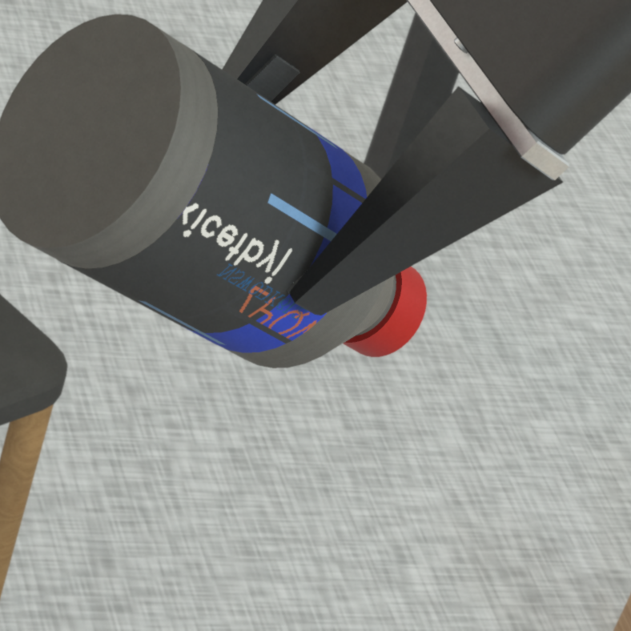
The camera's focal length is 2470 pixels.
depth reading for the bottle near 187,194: 62.3 cm
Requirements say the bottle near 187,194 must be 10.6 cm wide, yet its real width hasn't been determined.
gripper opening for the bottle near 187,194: 6.3 cm
